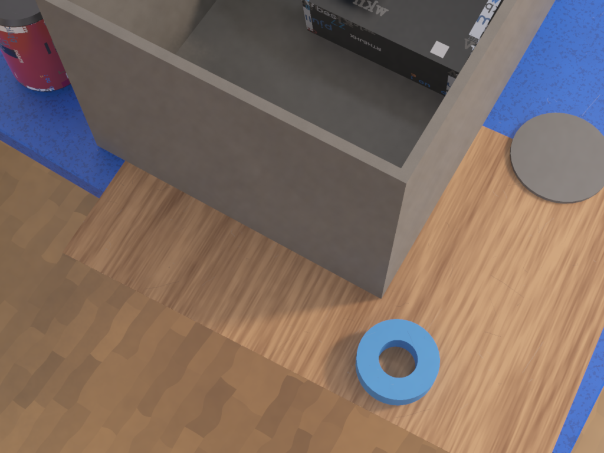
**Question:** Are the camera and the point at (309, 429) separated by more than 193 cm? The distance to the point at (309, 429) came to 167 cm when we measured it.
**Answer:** No.

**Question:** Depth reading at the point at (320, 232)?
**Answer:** 74 cm.

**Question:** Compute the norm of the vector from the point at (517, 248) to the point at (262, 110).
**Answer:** 31 cm.

